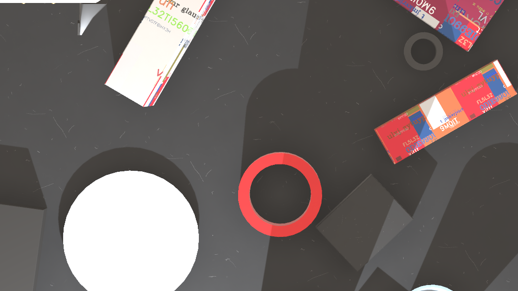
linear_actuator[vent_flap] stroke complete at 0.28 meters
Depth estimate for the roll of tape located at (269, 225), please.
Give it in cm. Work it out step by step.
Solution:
True span ≈ 10.2 cm
Opposite edges: (238, 194), (321, 194)
Apparent span = 321 − 238 = 83 px
Focal length ≈ 2360 px
Distance from the camera = focal length × true span / apparent span = 2360 × 10.2 / 83 = 290.0 cm
